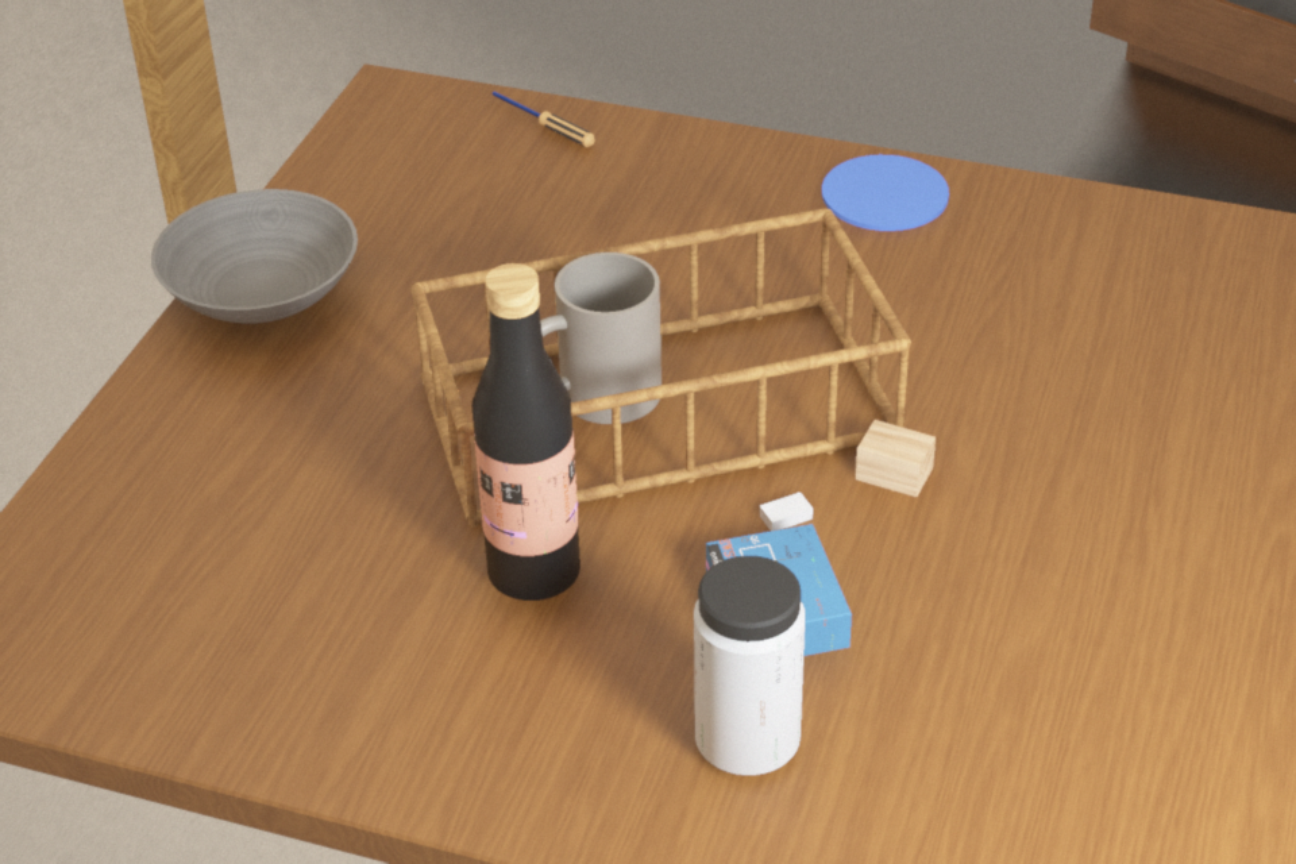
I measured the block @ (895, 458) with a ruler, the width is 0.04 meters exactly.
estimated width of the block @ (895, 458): 0.04 meters.
